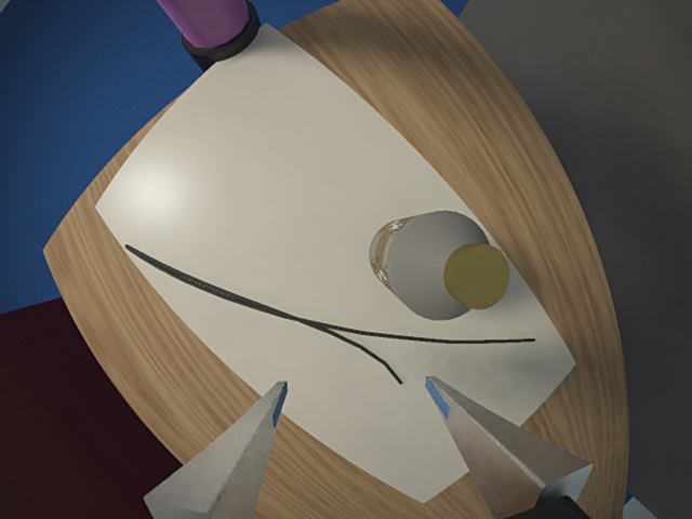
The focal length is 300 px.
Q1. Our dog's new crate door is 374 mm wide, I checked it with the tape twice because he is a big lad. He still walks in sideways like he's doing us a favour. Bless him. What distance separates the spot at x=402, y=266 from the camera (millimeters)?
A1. ~162 mm

